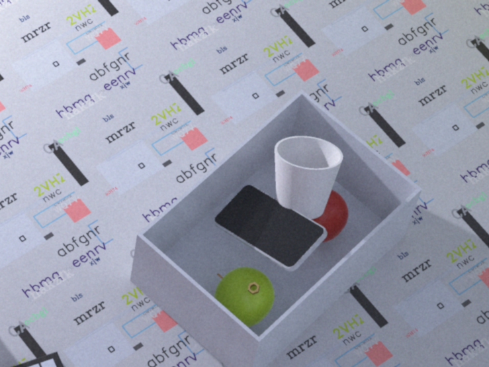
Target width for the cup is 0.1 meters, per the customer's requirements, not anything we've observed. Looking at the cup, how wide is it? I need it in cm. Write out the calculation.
Distance ≈ 264.6 cm
Edge pixels: (275, 164), (332, 185)
Span in pixels = √((332 - 275)² + (185 - 164)²) = 61 px
Focal length ≈ 2170 px
Actual span = distance × span in pixels / focal length = 264.6 × 61 / 2170 = 7.4 cm
